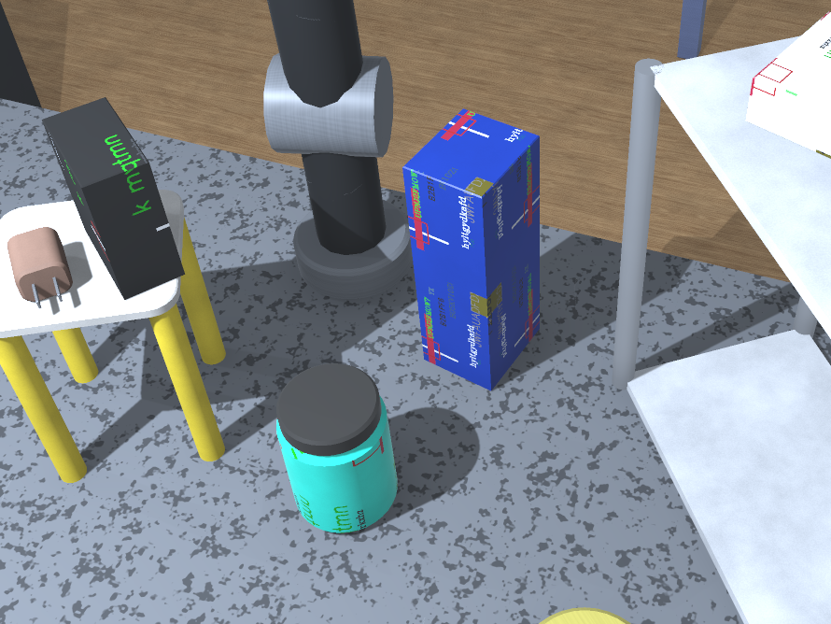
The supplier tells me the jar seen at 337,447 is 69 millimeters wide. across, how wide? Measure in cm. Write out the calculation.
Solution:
Actual span = 6.9 cm (from the question)
Answer: 6.9 cm
